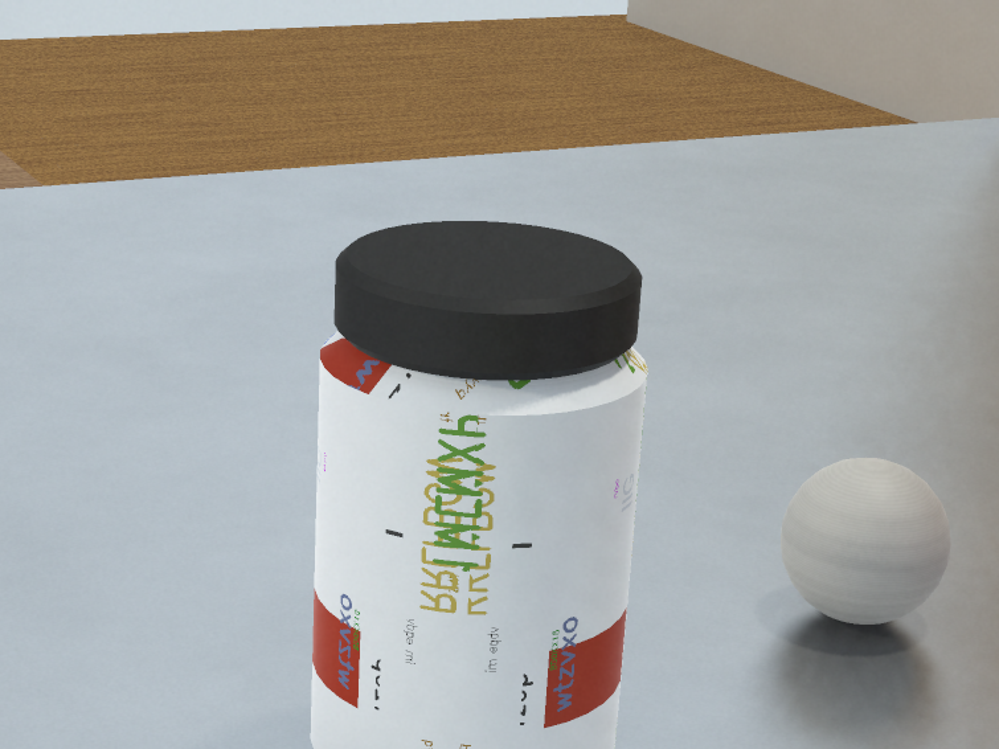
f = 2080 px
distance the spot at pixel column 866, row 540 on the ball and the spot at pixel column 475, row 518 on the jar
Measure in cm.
13.7 centimeters
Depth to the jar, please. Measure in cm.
Approximately 37.6 centimeters.
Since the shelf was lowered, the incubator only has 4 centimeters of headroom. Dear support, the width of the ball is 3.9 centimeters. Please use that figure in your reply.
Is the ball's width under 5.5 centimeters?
Yes
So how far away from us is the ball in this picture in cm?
48 centimeters.
